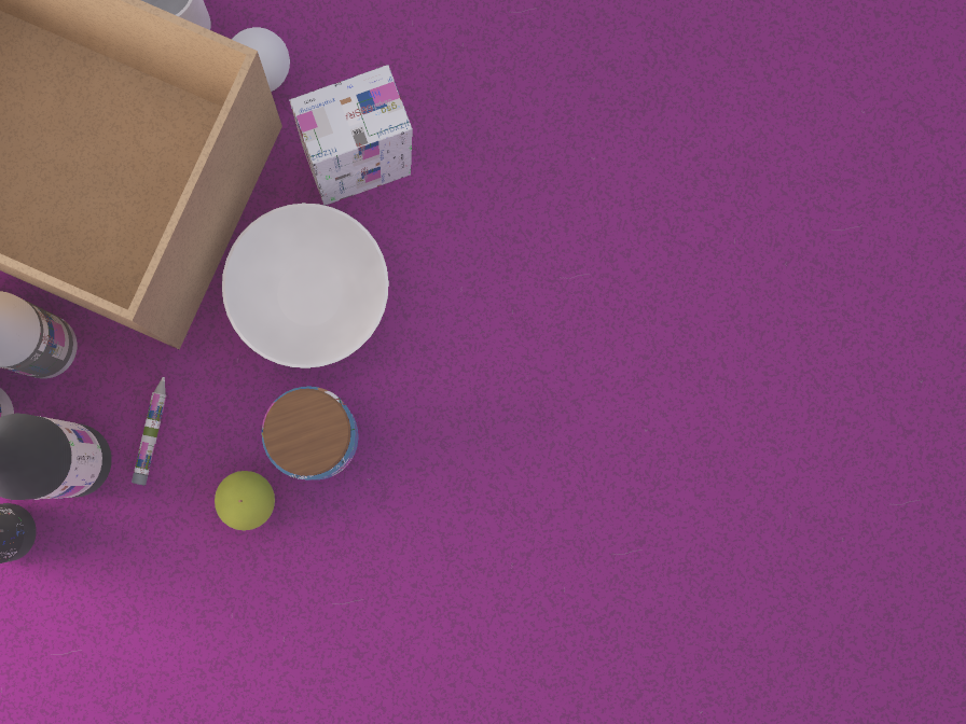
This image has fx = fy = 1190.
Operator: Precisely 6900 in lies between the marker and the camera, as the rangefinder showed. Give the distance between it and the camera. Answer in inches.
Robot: Roughly 47.7 in. The 6900 in figure must have the wrong number or unit.
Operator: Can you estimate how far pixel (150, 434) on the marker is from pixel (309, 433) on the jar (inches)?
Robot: 7.9 in
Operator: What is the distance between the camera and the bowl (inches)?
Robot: 48.6 in
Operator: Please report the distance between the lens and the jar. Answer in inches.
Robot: 43.6 in
